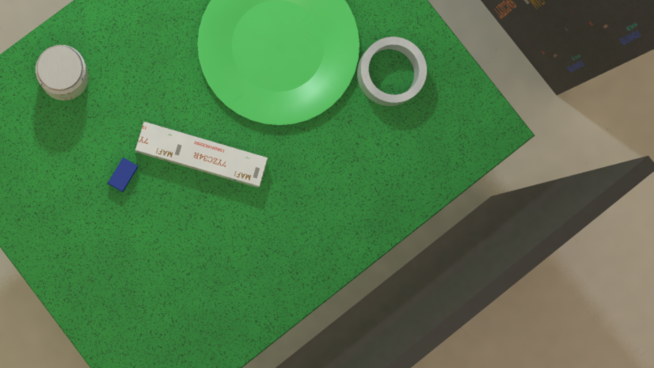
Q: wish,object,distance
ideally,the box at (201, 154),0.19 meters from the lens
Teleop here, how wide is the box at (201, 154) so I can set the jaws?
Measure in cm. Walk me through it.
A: Distance ≈ 229.6 cm
Endpoints: (196, 170), (205, 139)
Span in pixels = √((205 - 196)² + (170 - 139)²) = 32 px
Focal length ≈ 1550 px
Real span = distance × span in pixels / focal length = 229.6 × 32 / 1550 = 4.7 cm
